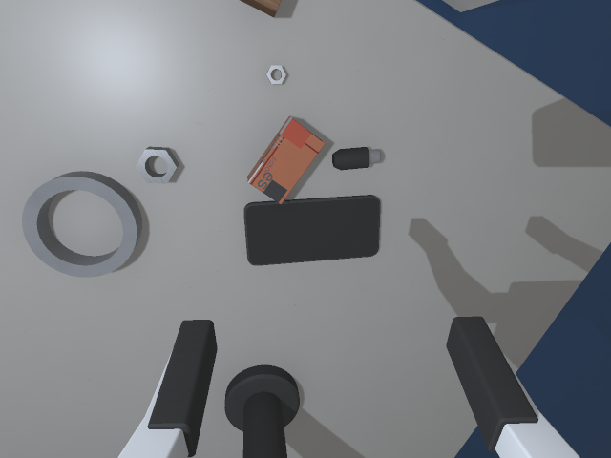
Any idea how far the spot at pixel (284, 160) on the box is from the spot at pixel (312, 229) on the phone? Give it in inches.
3.4
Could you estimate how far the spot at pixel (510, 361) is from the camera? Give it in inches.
21.8
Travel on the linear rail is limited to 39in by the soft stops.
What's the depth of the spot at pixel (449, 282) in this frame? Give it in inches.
19.7
